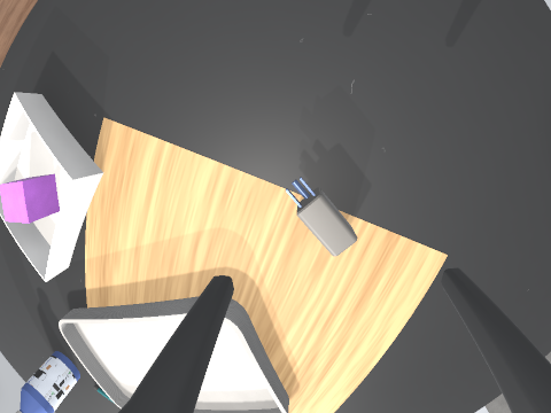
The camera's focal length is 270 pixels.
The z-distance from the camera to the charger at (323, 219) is 0.178 meters.
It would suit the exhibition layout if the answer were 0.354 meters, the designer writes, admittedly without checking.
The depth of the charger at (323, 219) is 0.178 meters.
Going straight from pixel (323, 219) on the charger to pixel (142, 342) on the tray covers 0.269 meters.
